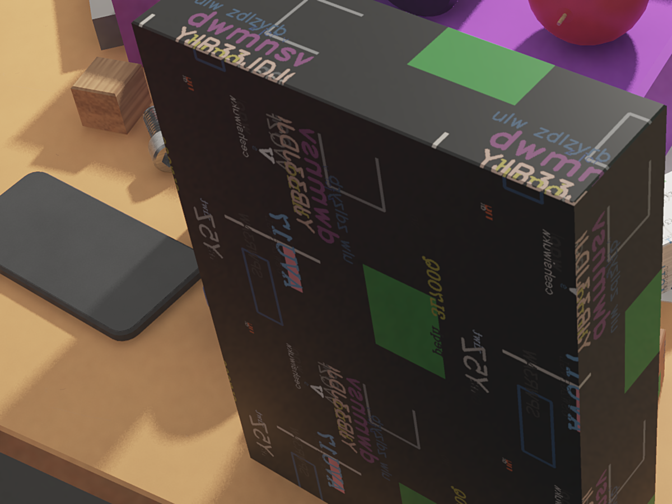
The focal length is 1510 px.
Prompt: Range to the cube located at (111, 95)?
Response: 98.5 cm

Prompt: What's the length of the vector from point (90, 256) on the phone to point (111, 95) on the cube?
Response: 12.6 cm

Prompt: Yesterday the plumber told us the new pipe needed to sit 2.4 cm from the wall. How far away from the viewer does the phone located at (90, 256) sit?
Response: 91.5 cm

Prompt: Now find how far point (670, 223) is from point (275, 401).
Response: 24.9 cm

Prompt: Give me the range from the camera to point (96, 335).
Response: 87.9 cm

